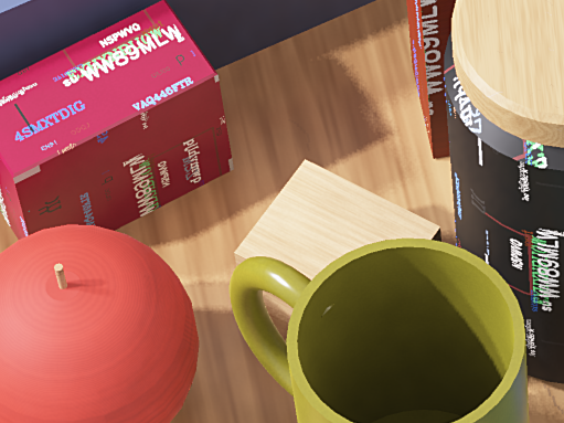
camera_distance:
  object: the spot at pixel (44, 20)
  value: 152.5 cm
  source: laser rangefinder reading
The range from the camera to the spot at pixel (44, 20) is 152.5 cm.
